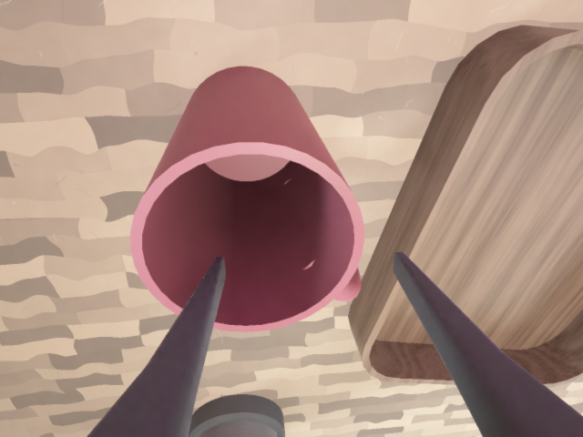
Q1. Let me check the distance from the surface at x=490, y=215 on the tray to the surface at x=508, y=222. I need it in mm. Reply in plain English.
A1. From the surface at x=490, y=215 on the tray to the surface at x=508, y=222 it is 18 mm.

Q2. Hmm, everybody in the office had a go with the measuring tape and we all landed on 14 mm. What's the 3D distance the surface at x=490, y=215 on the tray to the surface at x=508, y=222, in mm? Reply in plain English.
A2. As the crow flies, the surface at x=490, y=215 on the tray to the surface at x=508, y=222 is 14 mm.

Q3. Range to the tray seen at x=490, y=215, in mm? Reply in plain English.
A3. The tray seen at x=490, y=215 has a depth from the camera of 197 mm.

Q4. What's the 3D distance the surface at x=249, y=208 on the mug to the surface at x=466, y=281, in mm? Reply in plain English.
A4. Straight-line distance, the surface at x=249, y=208 on the mug to the surface at x=466, y=281: 154 mm.

